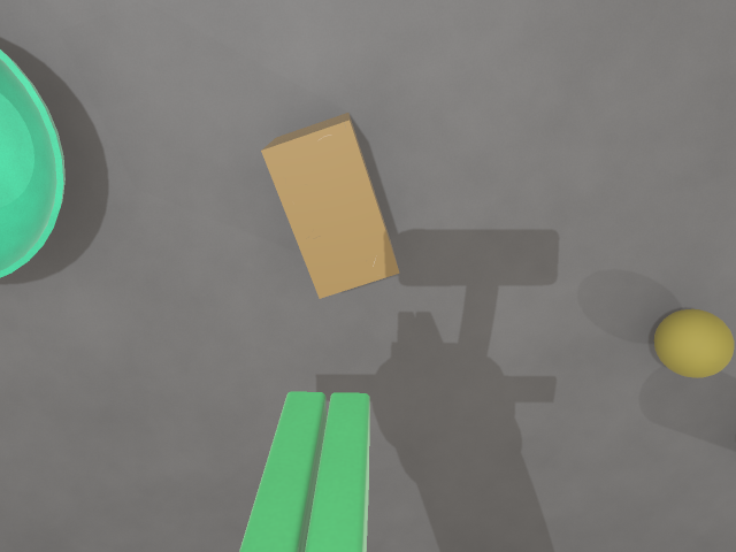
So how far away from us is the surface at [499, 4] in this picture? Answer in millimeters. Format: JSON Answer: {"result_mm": 259}
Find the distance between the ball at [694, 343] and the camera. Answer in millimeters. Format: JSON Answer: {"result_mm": 291}
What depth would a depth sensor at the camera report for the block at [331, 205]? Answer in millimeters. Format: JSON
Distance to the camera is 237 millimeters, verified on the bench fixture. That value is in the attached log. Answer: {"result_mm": 237}
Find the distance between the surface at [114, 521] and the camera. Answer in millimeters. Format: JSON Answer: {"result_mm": 362}
